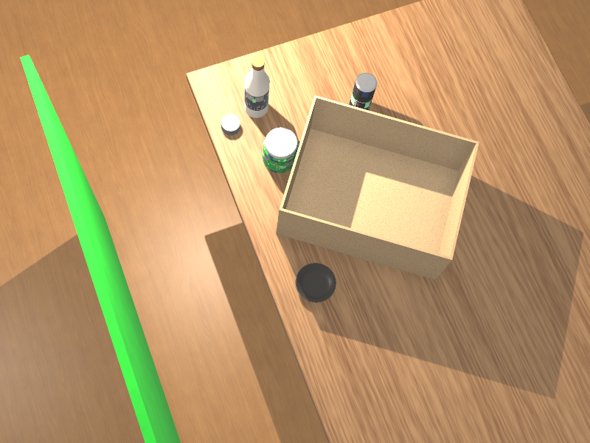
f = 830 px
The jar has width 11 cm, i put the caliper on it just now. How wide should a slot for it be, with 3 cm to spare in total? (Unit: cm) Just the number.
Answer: 14
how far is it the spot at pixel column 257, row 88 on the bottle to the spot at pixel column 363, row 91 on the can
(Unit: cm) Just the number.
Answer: 36
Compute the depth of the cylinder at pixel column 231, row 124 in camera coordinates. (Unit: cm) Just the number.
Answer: 287
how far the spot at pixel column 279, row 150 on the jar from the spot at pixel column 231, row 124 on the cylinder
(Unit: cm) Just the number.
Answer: 24
